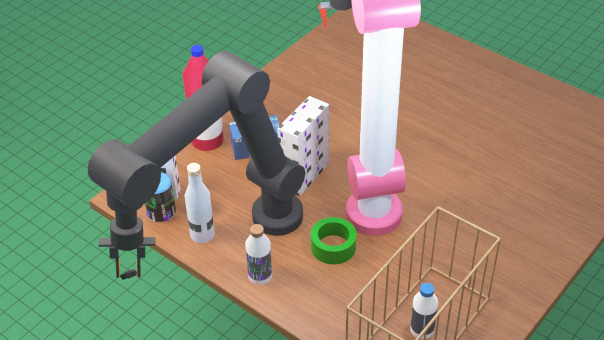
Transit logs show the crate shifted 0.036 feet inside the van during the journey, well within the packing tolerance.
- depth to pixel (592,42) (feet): 12.9
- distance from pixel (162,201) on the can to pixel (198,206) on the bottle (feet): 0.4
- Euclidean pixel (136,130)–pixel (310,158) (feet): 4.3
